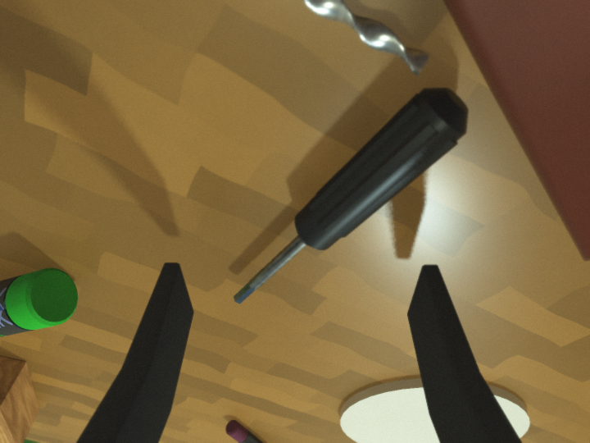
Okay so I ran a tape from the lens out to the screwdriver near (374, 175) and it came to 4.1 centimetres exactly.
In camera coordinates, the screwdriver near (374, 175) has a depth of 4.1 centimetres.
